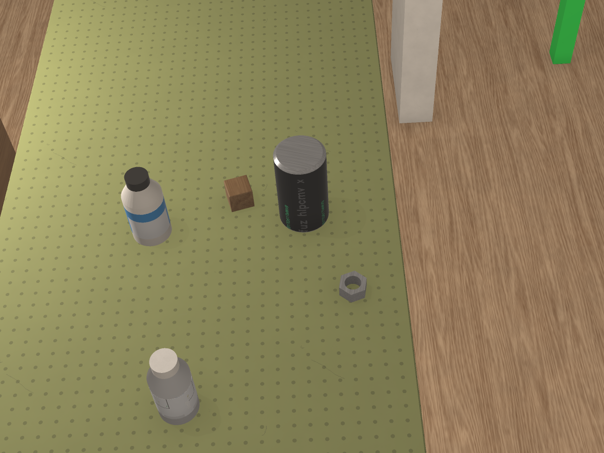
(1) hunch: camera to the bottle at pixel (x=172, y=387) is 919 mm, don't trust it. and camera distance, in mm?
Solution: ~939 mm.
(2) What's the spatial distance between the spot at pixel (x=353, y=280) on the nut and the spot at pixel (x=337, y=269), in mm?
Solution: ~31 mm.
